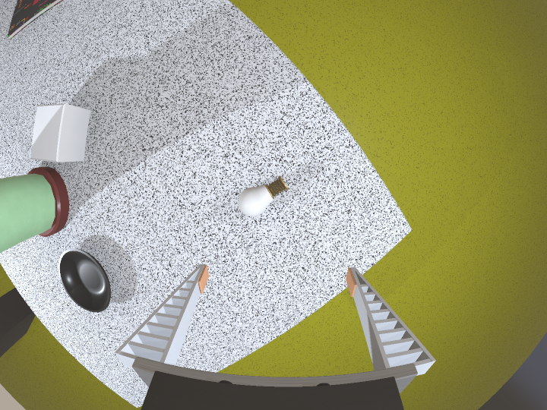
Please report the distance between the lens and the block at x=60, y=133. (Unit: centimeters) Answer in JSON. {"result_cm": 17}
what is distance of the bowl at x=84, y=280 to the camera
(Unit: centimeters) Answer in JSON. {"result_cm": 24.3}
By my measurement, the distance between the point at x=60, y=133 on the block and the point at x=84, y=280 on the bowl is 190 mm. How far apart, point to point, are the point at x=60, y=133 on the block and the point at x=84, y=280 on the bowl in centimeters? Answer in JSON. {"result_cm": 19}
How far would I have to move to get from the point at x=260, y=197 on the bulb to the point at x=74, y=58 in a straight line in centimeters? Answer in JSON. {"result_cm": 30.5}
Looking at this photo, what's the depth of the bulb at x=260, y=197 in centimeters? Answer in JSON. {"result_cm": 22.1}
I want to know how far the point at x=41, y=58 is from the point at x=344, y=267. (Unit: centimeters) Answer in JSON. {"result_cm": 50.9}
